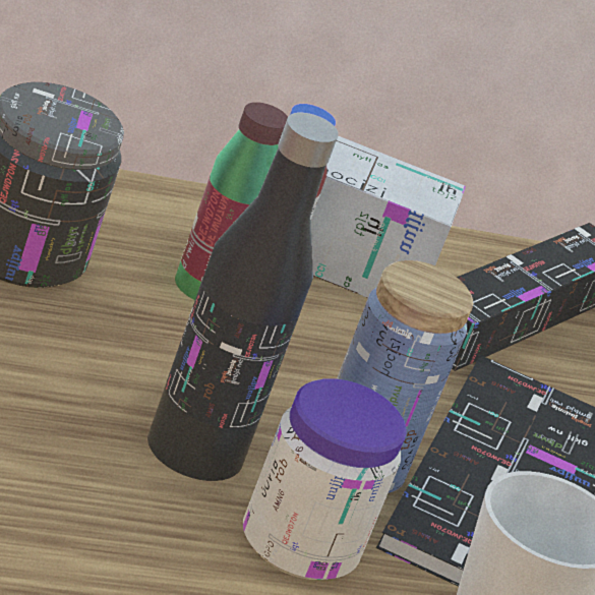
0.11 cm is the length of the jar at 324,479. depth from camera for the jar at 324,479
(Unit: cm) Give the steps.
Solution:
0.11 cm can't be right, so I'll go by the picture.
Real size ≈ 11.5 cm
Edge pixels: (288, 572), (362, 385)
Size in pixels = √((362 − 288)² + (572 − 385)²) = 201 px
Focal length ≈ 2740 px
Distance = focal length × real size ÷ size in pixels = 2740 × 11.5 ÷ 201 = 156.8 cm
